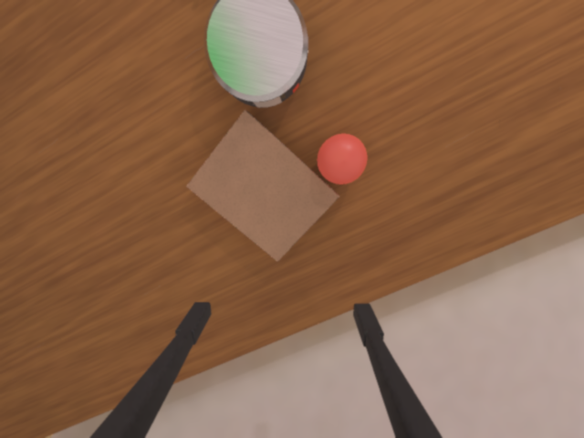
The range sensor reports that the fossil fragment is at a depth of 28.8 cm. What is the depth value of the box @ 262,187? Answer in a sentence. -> Along the camera's viewing axis, the box @ 262,187 is 23.9 cm out.
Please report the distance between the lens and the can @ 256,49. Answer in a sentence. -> The camera sees the can @ 256,49 at a depth of 19.8 cm.
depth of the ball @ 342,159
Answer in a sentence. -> The ball @ 342,159 sits 20.7 cm from the camera.
